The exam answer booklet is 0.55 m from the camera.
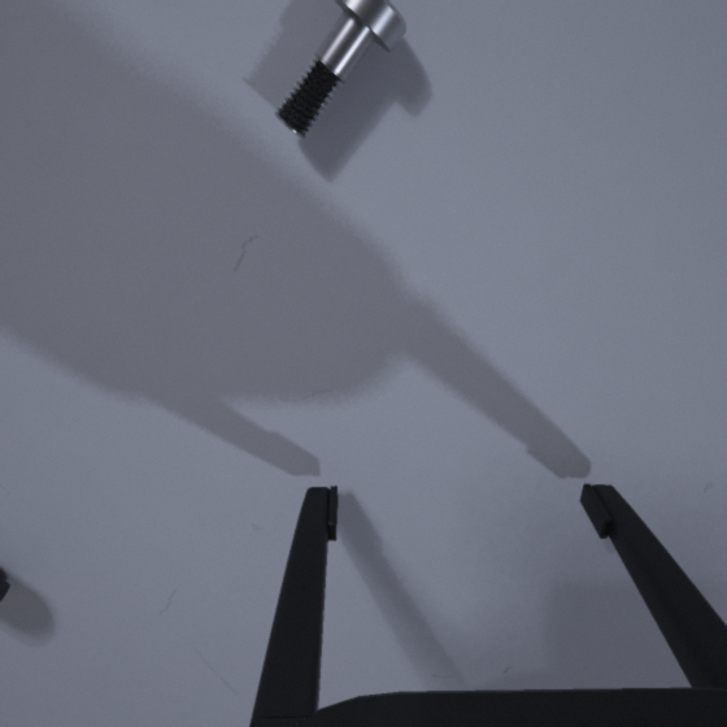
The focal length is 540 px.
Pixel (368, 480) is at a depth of 0.16 m.
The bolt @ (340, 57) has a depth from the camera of 0.1 m.
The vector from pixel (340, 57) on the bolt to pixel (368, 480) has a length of 0.11 m.
